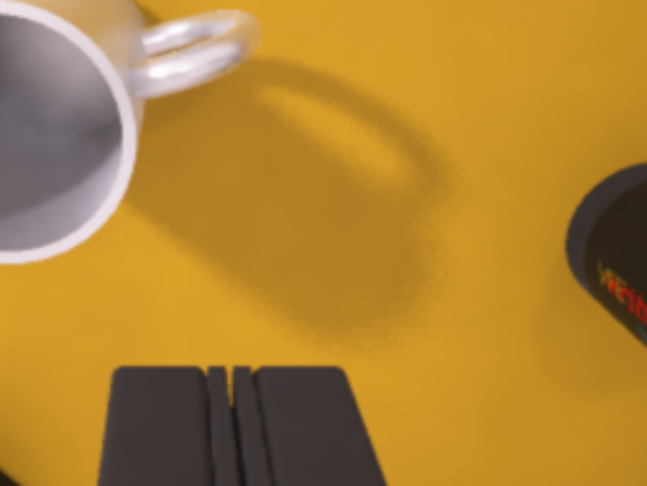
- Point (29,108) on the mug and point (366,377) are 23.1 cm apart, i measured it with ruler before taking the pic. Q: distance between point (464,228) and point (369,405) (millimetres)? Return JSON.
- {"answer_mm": 112}
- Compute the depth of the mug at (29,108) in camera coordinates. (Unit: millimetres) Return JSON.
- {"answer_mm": 353}
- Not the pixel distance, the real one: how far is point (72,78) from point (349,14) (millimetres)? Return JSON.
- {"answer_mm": 134}
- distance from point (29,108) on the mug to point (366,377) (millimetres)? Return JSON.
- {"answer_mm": 231}
